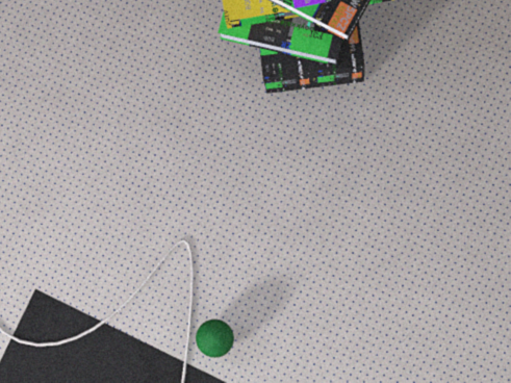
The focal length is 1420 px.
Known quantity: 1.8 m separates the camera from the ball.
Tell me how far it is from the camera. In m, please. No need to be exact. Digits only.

1.8

